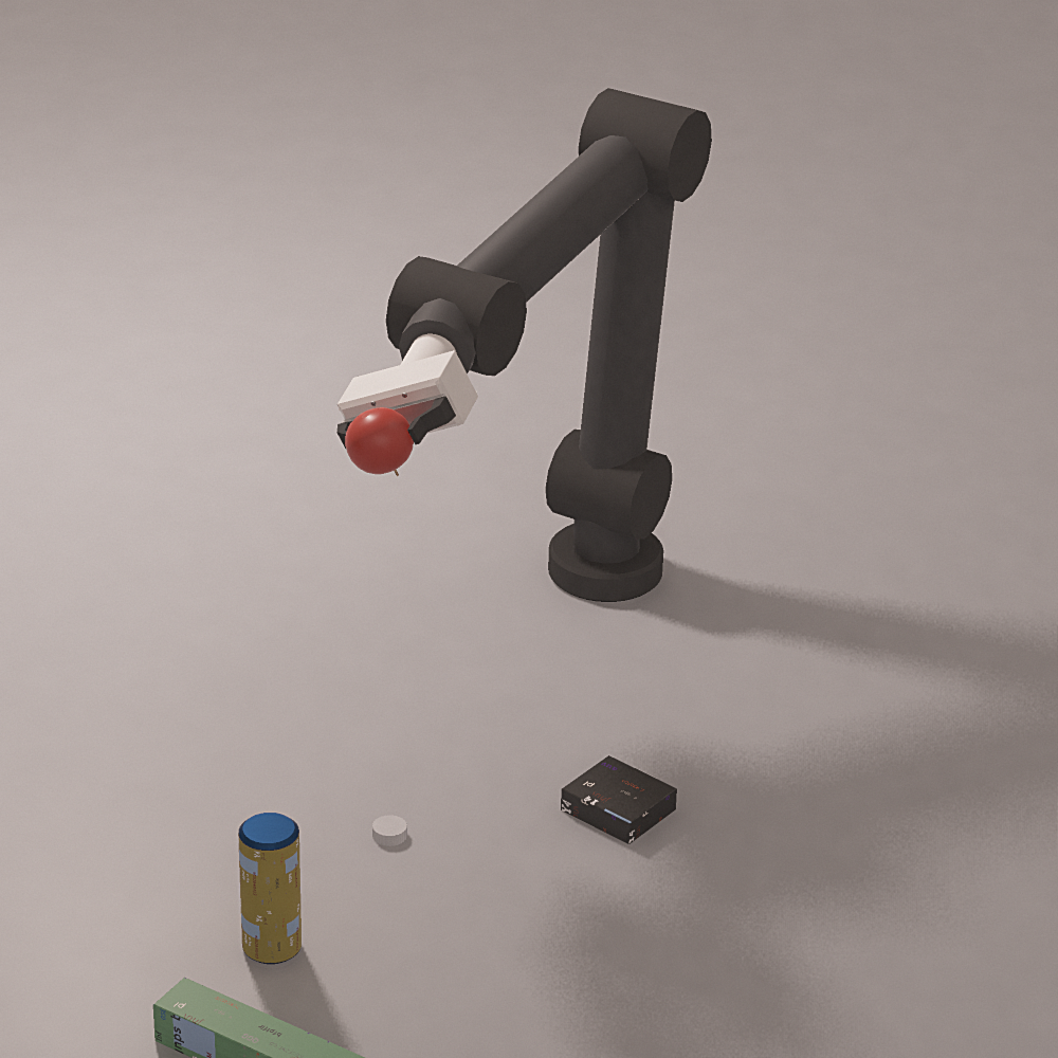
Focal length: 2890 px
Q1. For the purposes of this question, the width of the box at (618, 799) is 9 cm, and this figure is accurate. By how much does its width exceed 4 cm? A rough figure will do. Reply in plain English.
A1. It works out to 5 cm.

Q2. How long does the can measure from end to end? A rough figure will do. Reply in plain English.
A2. It's 14 cm long.

